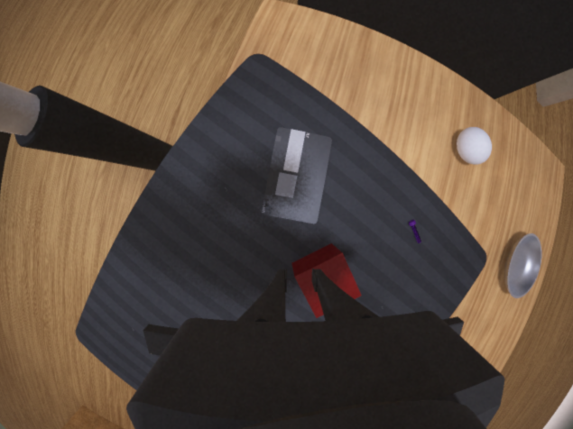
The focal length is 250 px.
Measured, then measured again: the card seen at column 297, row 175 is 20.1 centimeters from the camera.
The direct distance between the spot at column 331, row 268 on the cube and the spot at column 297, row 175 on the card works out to 7.8 centimeters.
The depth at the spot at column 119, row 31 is 69.1 centimeters.
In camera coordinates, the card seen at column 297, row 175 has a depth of 20.1 centimeters.
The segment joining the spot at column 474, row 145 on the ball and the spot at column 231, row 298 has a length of 25.2 centimeters.
